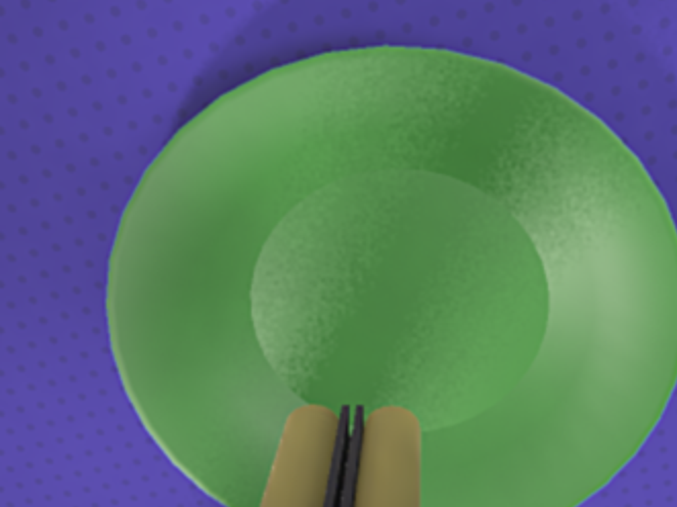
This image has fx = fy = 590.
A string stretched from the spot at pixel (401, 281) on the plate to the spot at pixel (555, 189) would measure 6 cm.
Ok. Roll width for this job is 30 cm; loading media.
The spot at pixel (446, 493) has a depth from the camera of 24 cm.
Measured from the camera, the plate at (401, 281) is 21 cm away.
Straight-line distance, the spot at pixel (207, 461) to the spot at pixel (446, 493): 9 cm.
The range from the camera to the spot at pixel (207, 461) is 23 cm.
